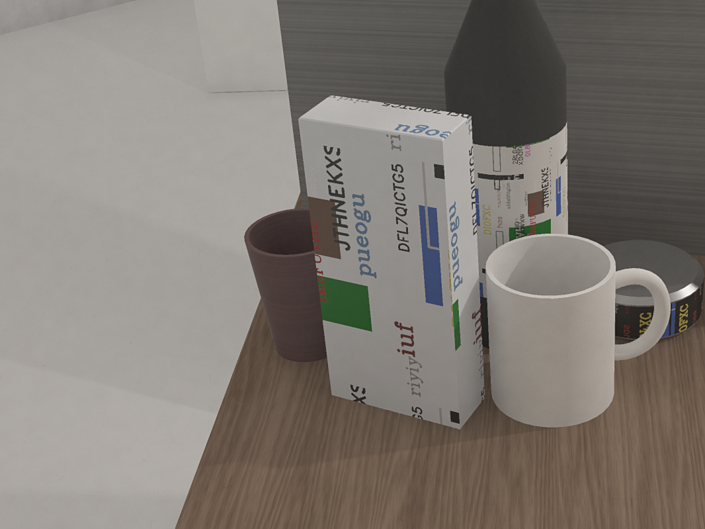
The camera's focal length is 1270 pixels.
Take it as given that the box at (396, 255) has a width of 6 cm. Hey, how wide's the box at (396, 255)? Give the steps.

Physical size ≈ 6.0 cm (from the question)
Answer: 6.0 cm
